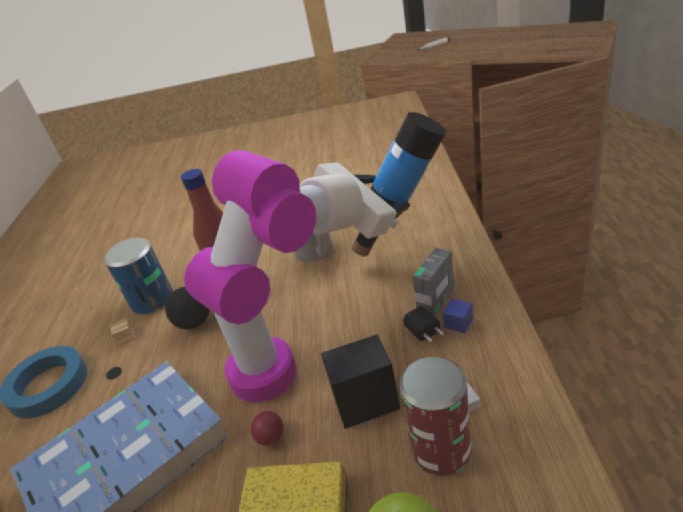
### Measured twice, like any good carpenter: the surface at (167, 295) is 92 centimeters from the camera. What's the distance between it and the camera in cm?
The depth is 92 centimeters.

